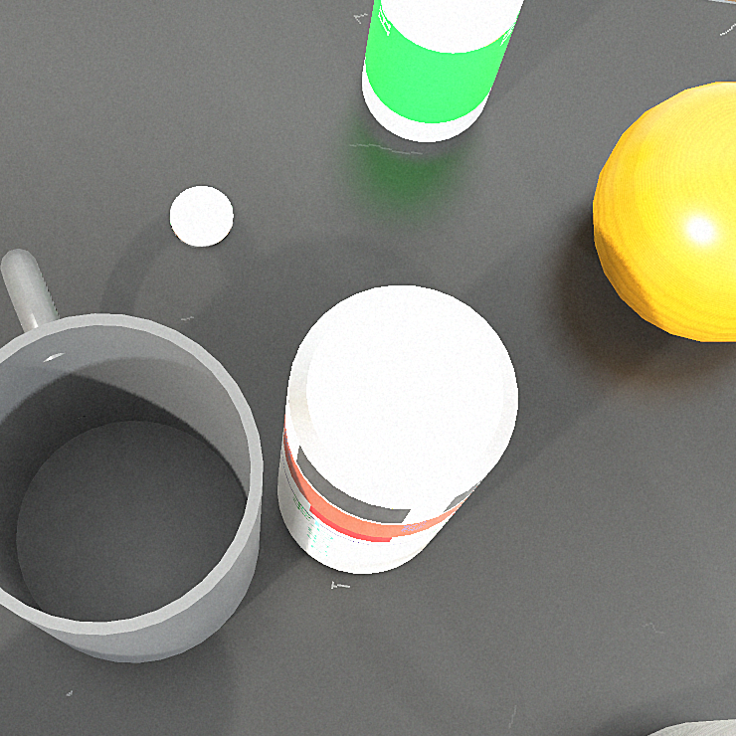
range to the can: 33.7cm
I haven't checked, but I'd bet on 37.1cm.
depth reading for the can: 33.7cm
